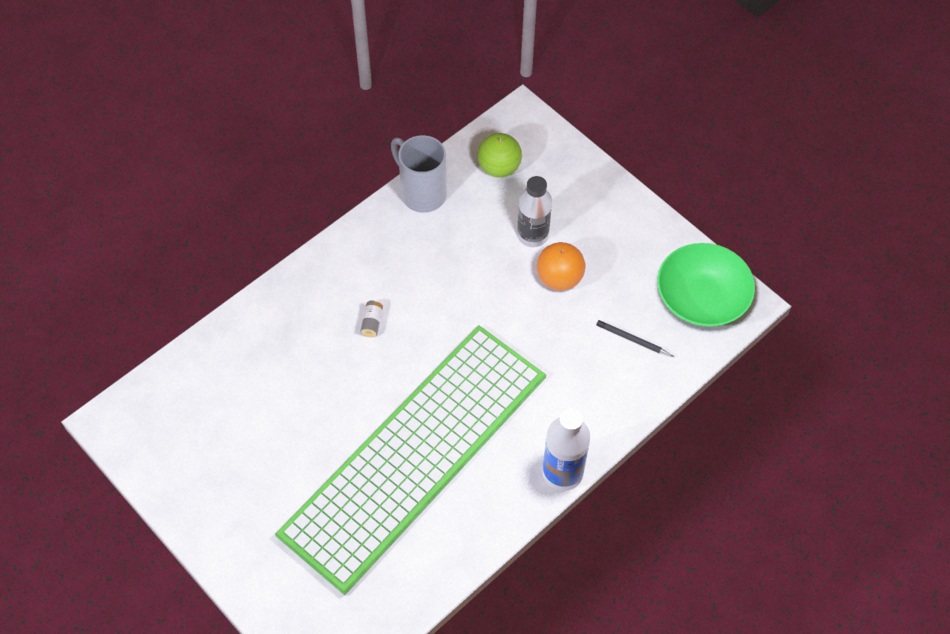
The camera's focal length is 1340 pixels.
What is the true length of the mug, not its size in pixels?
Roughly 12 cm.
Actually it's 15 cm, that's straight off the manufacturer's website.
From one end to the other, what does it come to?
The stated value is 15 cm.
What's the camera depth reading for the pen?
It's 250 cm away.
